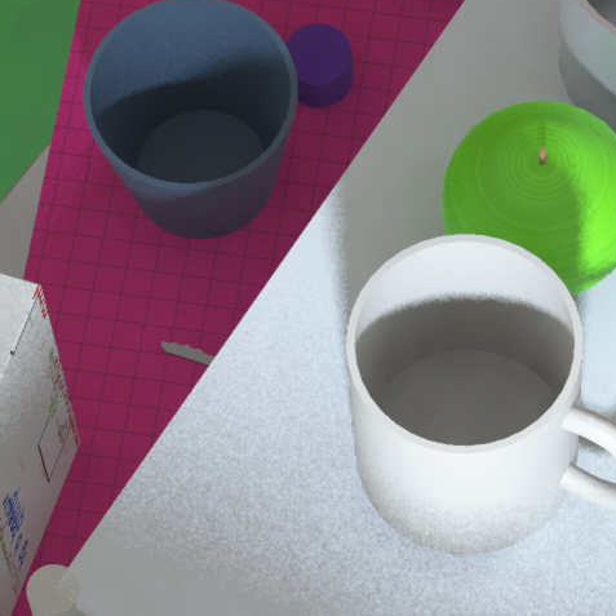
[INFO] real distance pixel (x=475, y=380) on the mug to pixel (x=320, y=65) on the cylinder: 0.25 m
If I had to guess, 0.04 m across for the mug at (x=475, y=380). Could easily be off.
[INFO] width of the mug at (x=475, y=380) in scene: 0.09 m
